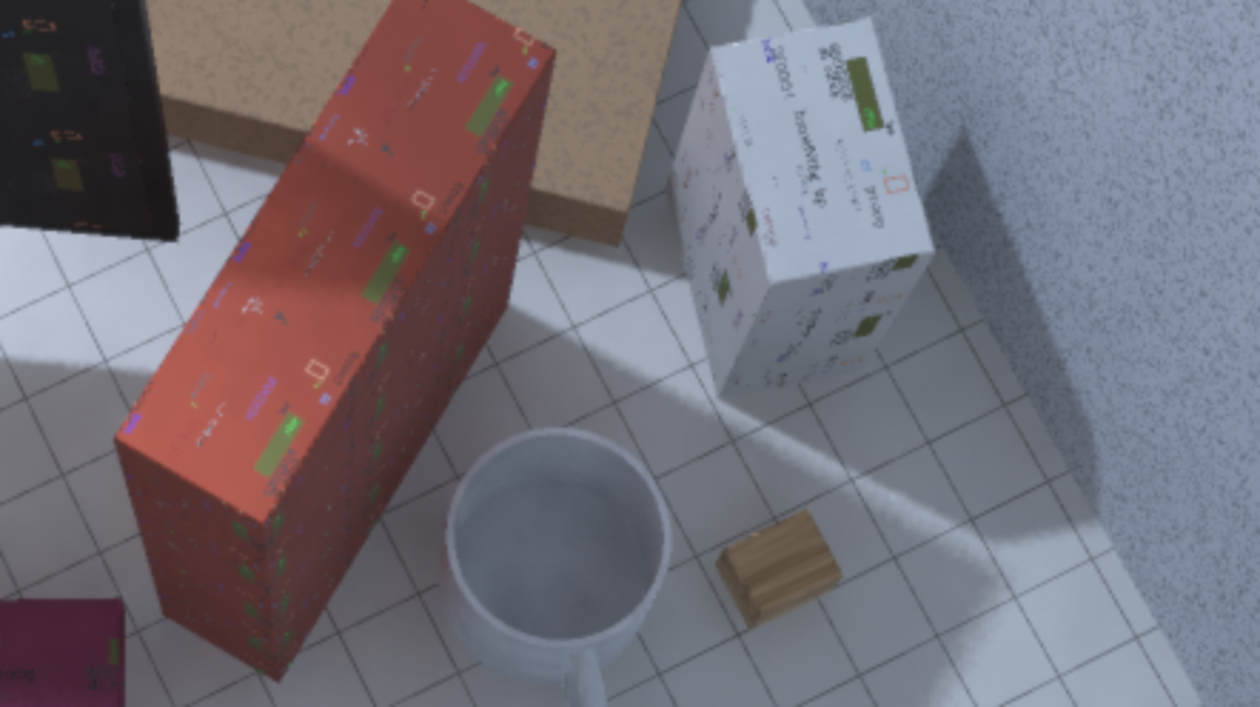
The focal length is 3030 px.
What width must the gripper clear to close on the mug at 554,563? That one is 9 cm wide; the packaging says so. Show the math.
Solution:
Actual size ~ 9.0 cm (given)
There's nothing to calculate: the width is 9.0 cm.
